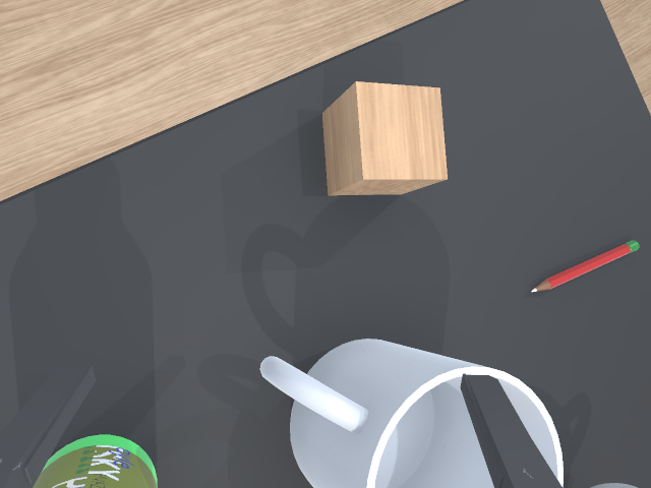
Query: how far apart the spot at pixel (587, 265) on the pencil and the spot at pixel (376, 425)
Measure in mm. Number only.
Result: 216
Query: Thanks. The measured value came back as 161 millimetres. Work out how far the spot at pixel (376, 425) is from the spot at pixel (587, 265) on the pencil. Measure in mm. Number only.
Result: 161
